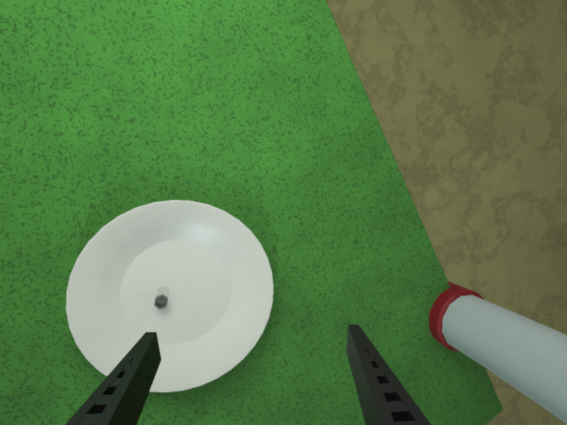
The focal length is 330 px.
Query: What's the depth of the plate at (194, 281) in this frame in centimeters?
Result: The camera is 37.6 centimeters from the plate at (194, 281).
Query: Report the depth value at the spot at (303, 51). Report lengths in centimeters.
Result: Around 39 centimeters.
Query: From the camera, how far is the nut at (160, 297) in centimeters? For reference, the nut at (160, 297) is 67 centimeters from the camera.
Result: 67 centimeters.
